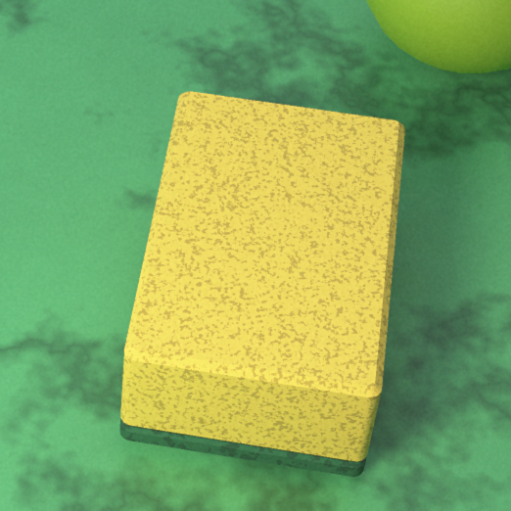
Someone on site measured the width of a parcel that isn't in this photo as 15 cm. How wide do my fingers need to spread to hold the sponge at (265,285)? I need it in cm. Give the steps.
Distance ≈ 49.9 cm
Endpoints: (143, 261), (389, 301)
Size in pixels = √((389 − 143)² + (301 − 261)²) = 249 px
Focal length ≈ 1870 px
True size = distance × size in pixels ÷ focal length = 49.9 × 249 ÷ 1870 = 6.6 cm
